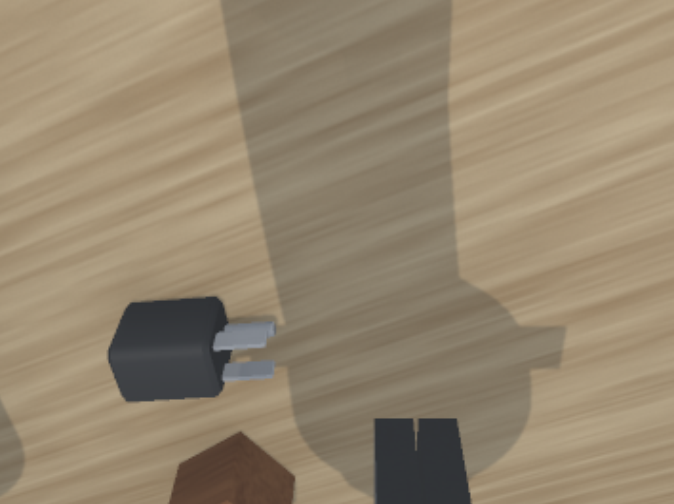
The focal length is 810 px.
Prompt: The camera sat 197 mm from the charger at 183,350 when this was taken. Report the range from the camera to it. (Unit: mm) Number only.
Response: 197

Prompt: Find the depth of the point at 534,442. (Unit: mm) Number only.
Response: 241

